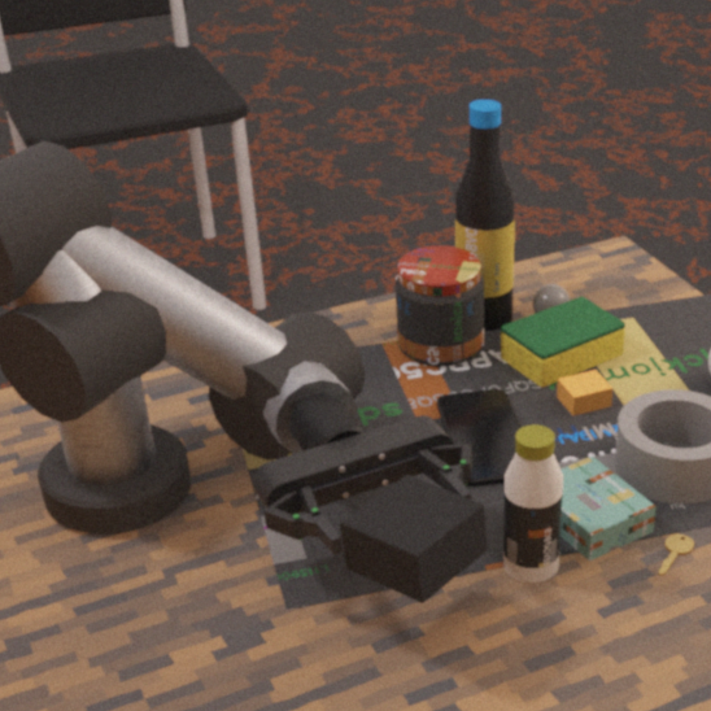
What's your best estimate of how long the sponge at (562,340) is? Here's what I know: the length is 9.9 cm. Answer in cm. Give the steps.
Physical span ~ 9.9 cm (given)
No estimate is needed, so the answer is 9.9 cm.
